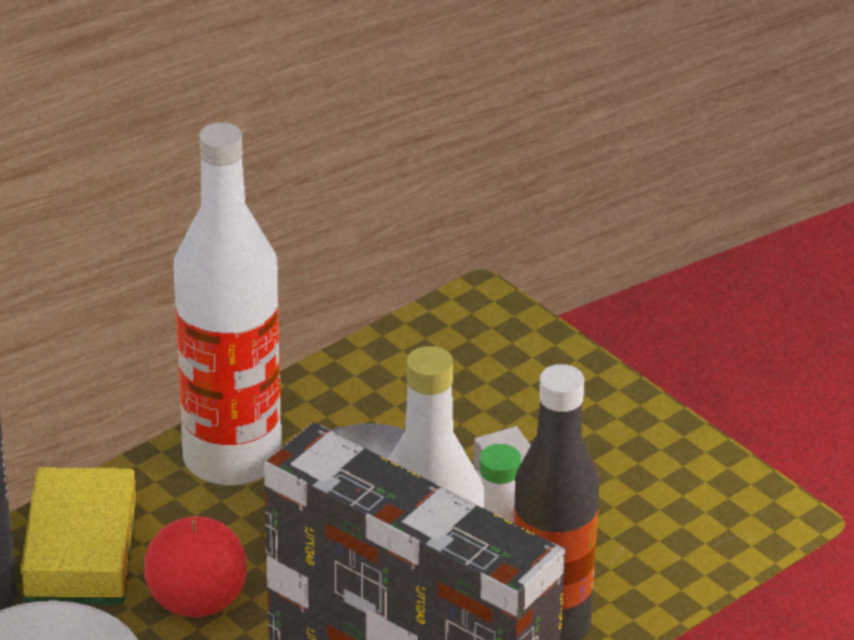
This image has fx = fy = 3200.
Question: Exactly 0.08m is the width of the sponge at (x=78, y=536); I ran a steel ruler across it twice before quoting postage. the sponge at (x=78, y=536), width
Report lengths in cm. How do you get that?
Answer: Real size = 8.0 cm (given)
There's nothing to calculate: the width is 8.0 cm.
